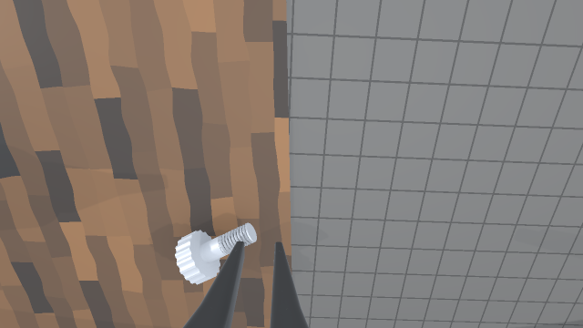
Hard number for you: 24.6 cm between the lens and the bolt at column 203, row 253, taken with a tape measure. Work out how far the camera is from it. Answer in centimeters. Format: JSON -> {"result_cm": 24.6}
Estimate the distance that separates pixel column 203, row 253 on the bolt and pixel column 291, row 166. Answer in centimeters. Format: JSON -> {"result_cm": 10.6}
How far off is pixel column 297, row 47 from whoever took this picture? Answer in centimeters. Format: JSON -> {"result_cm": 21.7}
